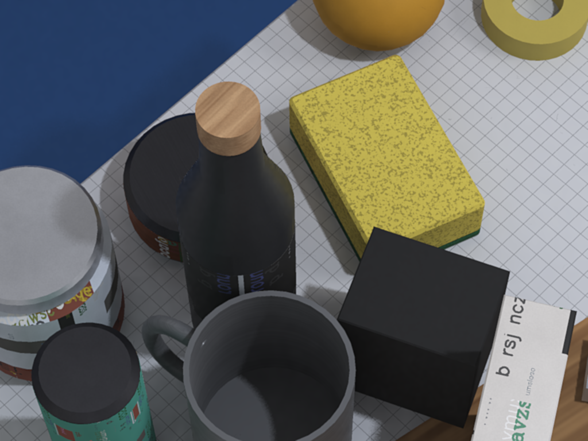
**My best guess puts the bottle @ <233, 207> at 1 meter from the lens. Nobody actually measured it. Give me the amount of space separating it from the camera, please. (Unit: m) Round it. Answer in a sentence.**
The camera is 0.91 meters from the bottle @ <233, 207>.

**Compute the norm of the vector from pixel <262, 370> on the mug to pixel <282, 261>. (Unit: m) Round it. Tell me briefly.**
Just about 0.11 meters.

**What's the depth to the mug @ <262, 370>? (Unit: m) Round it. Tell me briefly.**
Somewhere near 1.04 meters.

